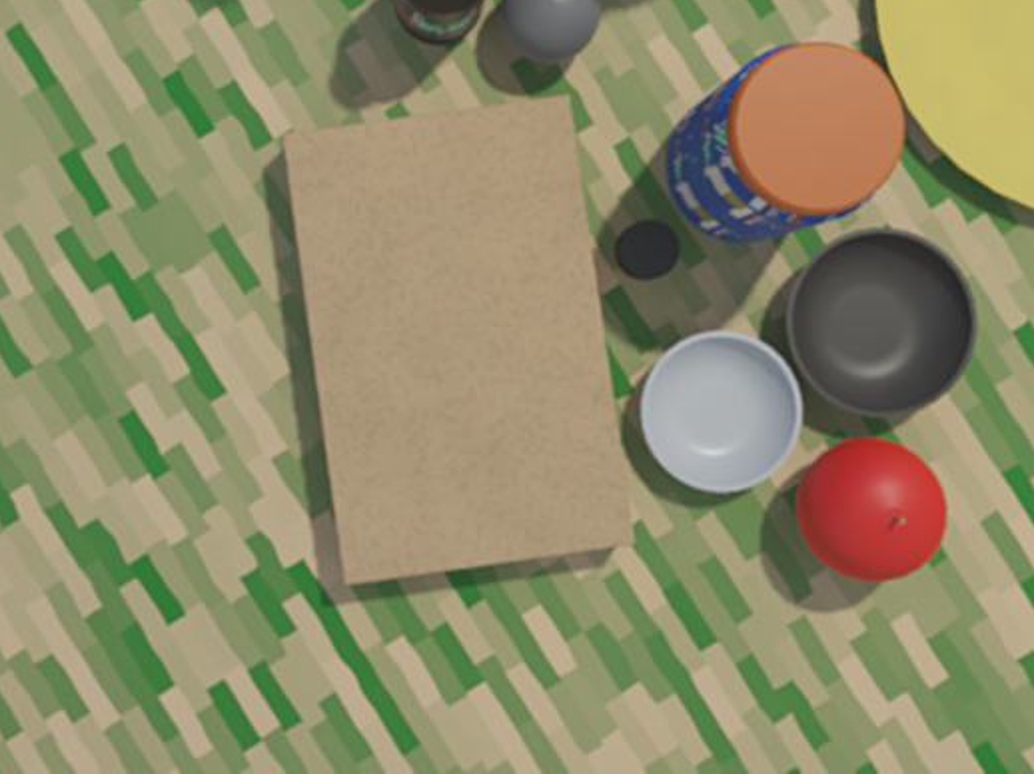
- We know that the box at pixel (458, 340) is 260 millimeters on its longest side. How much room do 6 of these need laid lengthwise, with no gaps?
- Going by the figure you gave, it's 1560 millimeters.
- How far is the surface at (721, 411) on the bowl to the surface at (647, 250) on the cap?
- I get 108 millimeters.
